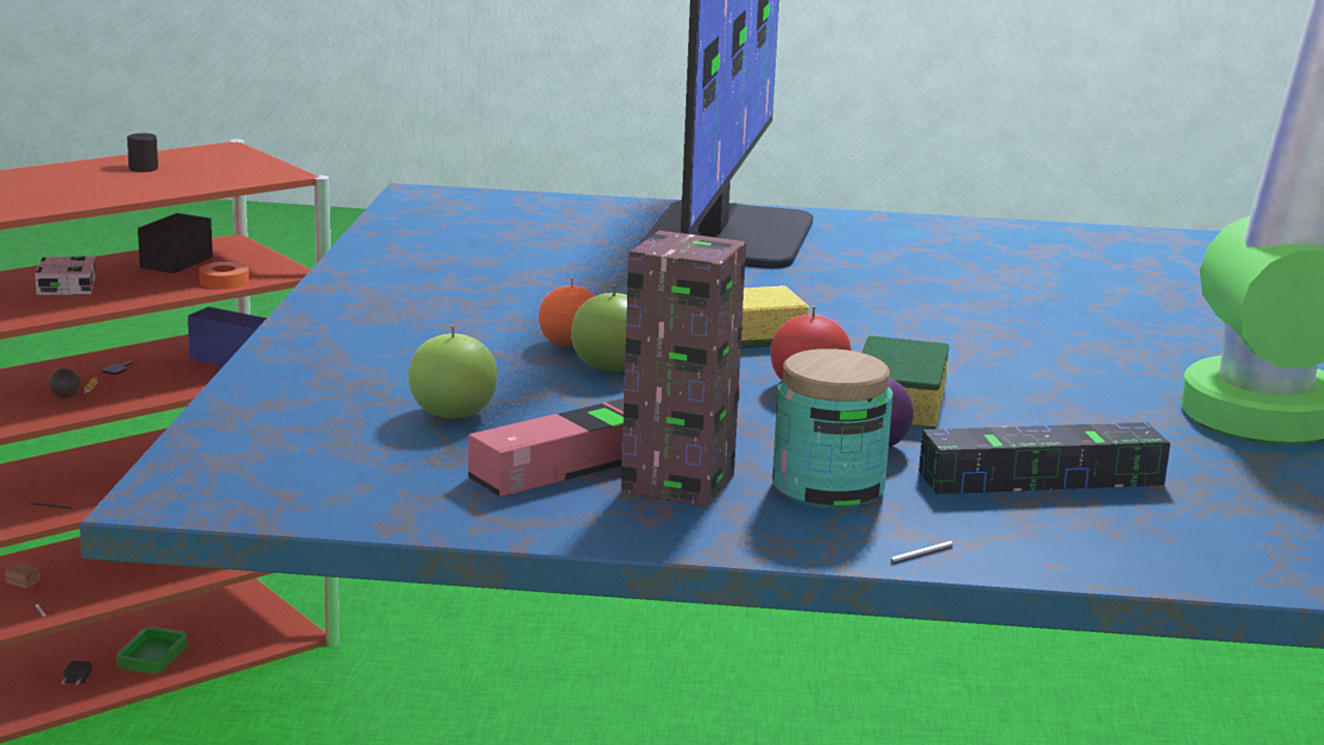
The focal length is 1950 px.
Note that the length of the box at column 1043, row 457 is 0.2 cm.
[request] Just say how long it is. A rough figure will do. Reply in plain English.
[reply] About 0.2 m, going by the photo. Is 0.2 cm a typo?
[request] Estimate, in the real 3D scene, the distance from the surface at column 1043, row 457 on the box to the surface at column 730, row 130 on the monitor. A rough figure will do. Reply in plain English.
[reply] It's about 0.7 m.
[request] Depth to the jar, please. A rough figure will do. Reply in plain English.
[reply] Estimated at 1.5 m.
